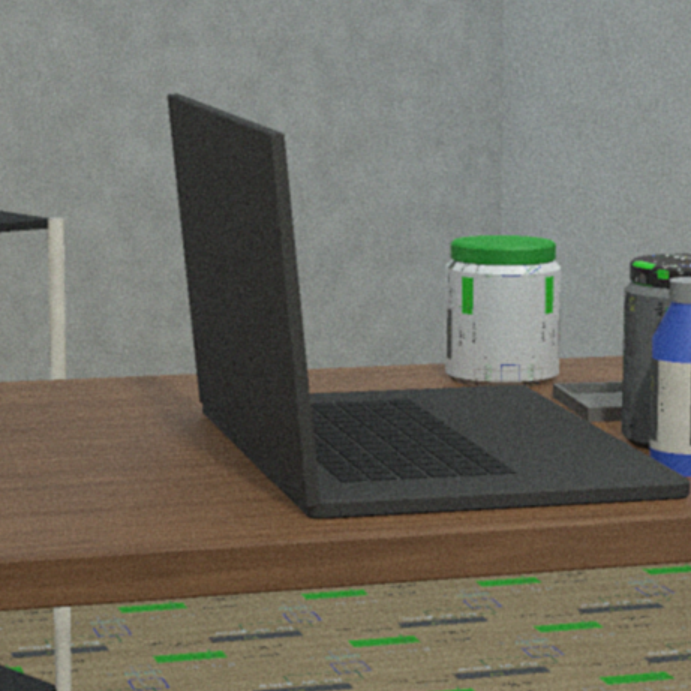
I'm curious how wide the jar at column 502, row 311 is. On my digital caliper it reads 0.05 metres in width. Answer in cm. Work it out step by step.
Real size = 5.0 cm (as stated)
There's nothing to calculate: the width is 5.0 cm.
